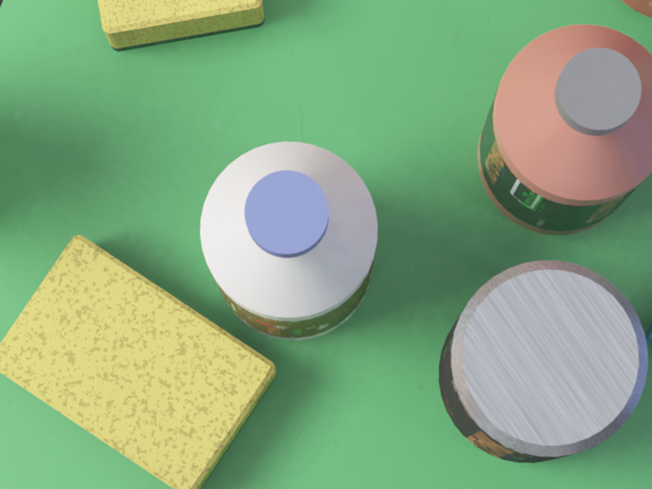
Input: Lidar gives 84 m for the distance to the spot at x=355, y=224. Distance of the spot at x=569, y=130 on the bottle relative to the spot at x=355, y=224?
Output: About 8.6 centimeters.
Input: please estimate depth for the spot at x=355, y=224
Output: About 84 centimeters, going by the photo. Is 84 m a typo?
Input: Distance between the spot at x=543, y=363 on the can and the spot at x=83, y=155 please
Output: About 23.6 centimeters.
